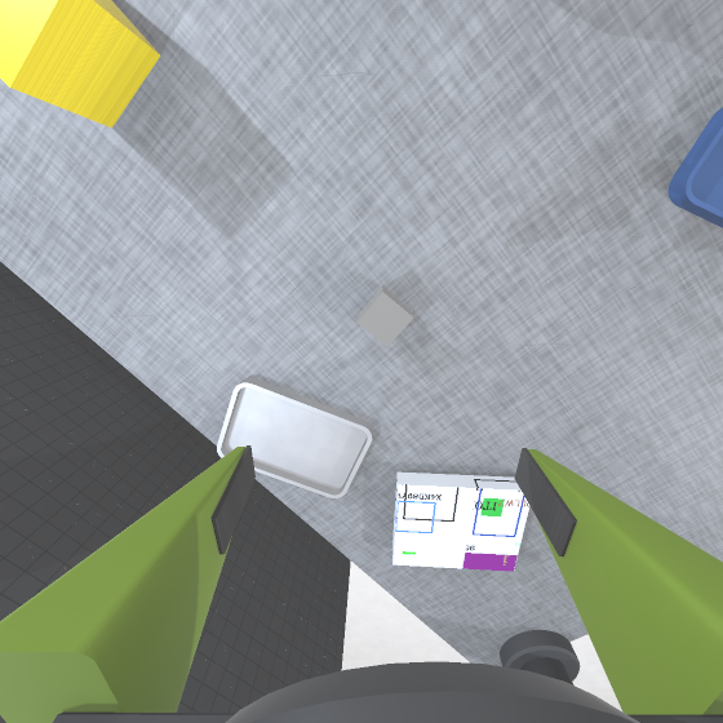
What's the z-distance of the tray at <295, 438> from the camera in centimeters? 33.3 cm.
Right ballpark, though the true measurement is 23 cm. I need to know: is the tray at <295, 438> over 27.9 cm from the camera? No.
